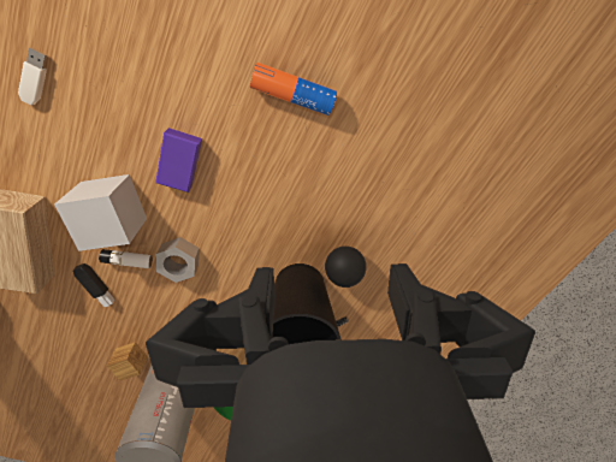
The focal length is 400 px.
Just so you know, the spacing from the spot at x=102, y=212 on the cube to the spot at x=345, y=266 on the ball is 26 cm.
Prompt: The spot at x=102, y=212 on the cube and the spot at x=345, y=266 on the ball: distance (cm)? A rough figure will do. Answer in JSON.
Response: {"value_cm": 26}

